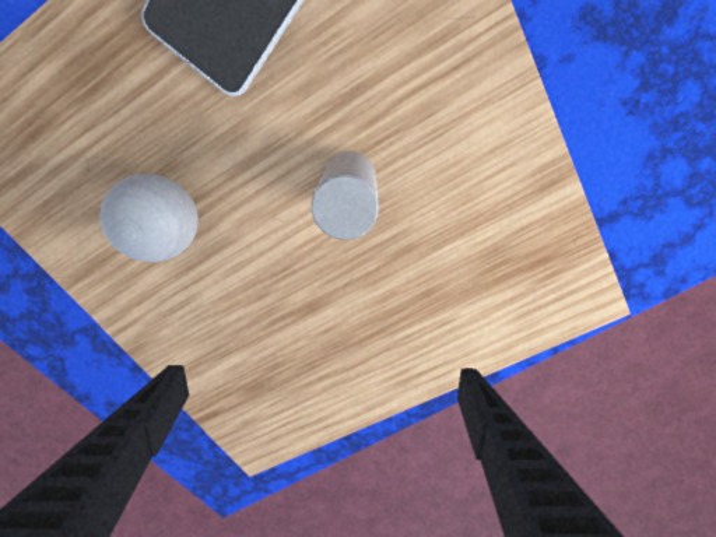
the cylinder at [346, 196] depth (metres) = 0.213
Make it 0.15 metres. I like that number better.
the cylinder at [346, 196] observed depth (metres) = 0.213
